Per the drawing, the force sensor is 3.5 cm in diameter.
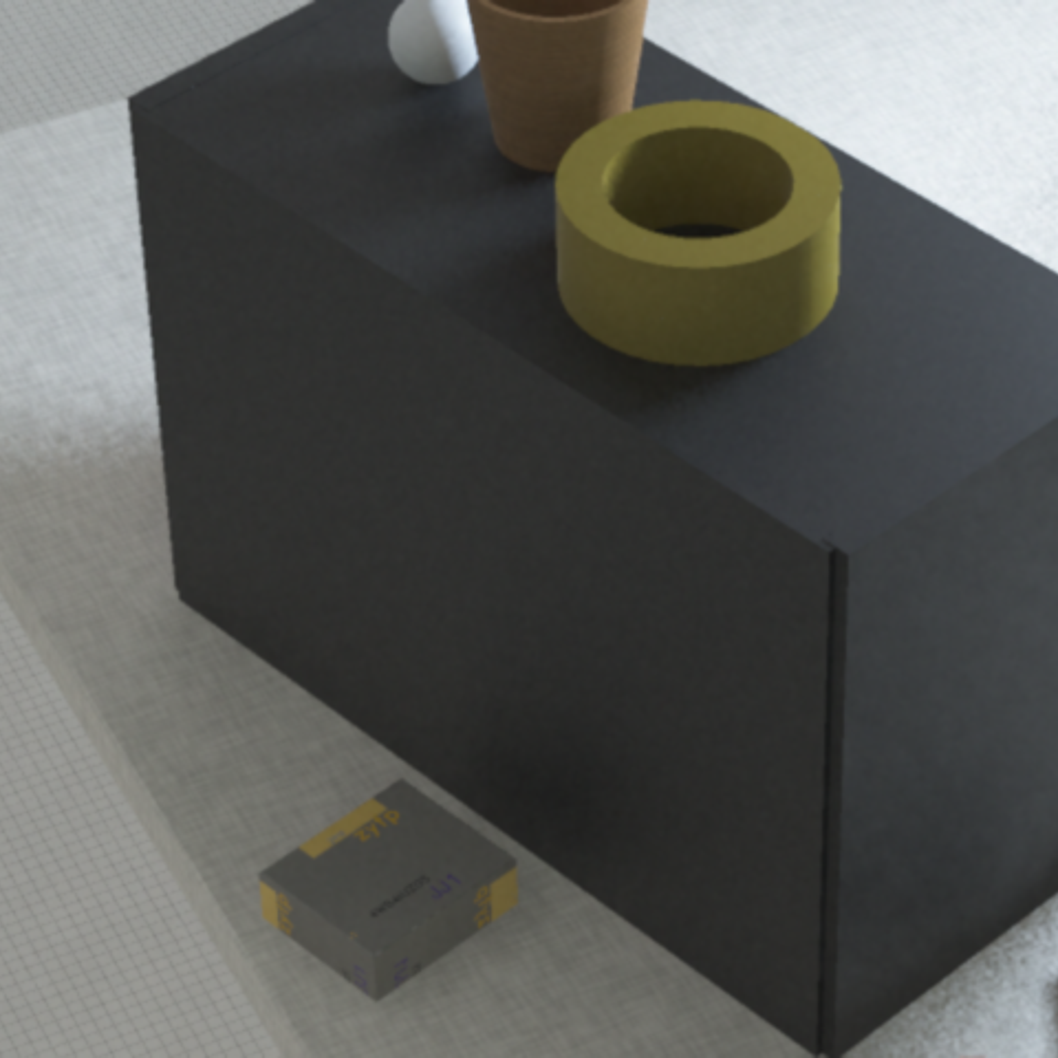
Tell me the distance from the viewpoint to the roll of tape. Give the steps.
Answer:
Actual size ≈ 11.0 cm
Opposite edges: (558, 233), (838, 233)
Size in the image = 838 - 558 = 280 px
Focal length ≈ 4530 px
Depth = focal length * actual size / size in the image = 4530 * 11.0 / 280 = 178.0 cm
